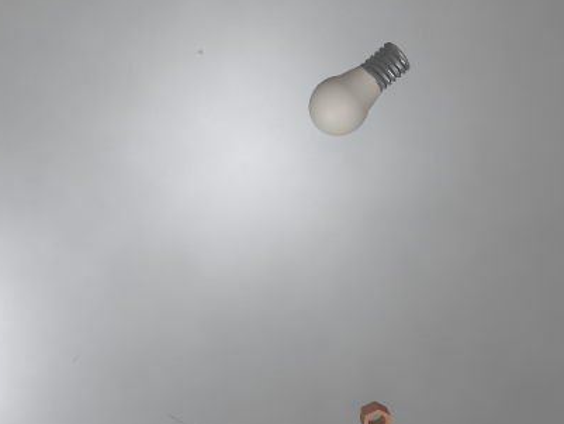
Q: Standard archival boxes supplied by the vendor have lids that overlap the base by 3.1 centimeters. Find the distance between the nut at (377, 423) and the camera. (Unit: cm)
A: 25.8
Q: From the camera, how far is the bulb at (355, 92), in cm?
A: 19.2
